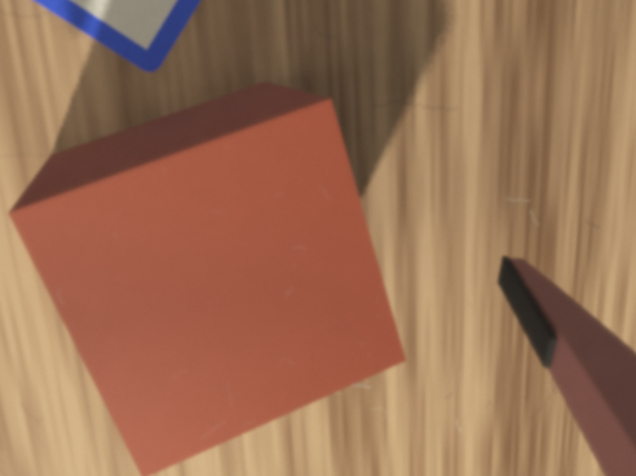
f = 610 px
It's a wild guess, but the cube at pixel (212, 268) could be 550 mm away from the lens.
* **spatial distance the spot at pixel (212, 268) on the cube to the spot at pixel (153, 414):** 32 mm.
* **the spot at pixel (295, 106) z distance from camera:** 115 mm.
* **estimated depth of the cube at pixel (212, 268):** 115 mm.
